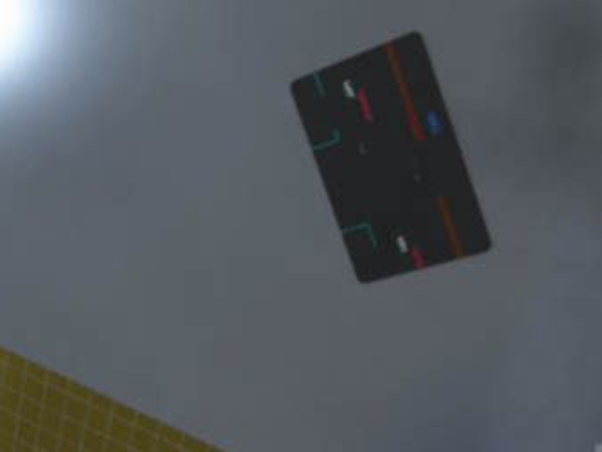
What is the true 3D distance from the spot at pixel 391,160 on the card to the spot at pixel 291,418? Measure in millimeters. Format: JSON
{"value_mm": 123}

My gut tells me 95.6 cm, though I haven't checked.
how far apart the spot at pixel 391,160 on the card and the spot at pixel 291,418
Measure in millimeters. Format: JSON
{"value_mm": 123}

